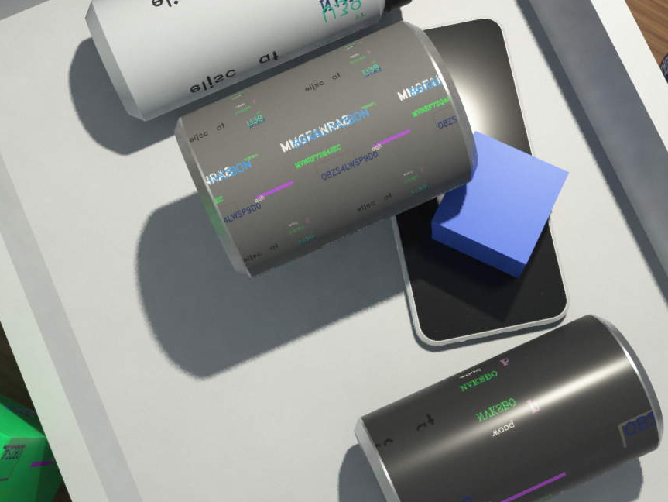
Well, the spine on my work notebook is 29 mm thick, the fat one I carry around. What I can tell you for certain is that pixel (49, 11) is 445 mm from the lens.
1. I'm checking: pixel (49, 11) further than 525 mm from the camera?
no
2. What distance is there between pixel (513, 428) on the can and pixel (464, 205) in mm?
approx. 79 mm
